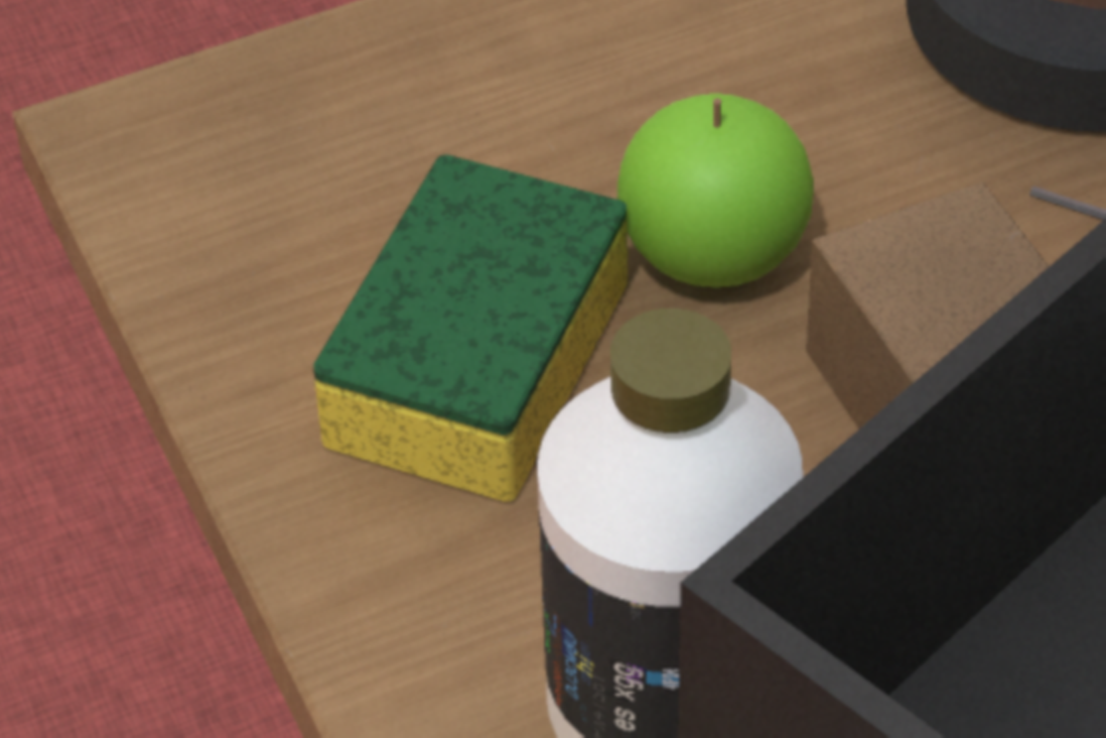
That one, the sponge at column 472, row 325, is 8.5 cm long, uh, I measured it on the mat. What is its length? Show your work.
Physical size = 8.5 cm (from the question)
No estimate is needed, so the answer is 8.5 cm.
